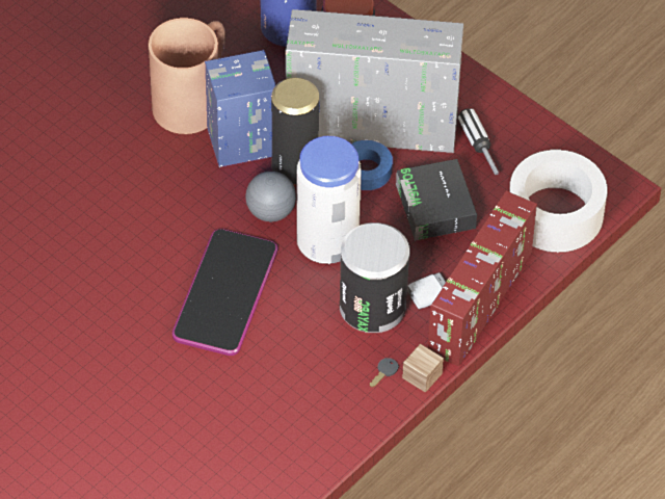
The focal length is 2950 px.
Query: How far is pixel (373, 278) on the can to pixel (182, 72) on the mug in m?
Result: About 0.35 m.
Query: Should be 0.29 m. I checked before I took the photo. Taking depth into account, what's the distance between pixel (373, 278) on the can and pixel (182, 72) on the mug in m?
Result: 0.29 m.
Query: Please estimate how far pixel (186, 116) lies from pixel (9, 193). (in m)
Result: About 0.18 m.
